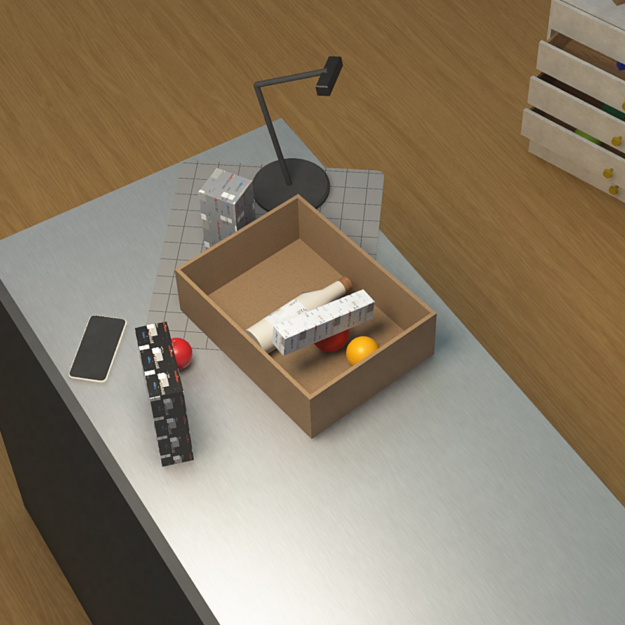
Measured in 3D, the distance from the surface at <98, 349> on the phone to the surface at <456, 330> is 0.68 meters.
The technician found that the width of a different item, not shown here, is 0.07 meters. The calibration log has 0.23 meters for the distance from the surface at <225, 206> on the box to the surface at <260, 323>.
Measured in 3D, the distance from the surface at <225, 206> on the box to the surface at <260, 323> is 0.23 meters.
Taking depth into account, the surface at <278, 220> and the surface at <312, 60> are 1.89 meters apart.
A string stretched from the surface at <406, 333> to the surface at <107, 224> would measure 0.71 meters.
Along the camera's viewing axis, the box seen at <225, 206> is 2.8 meters out.
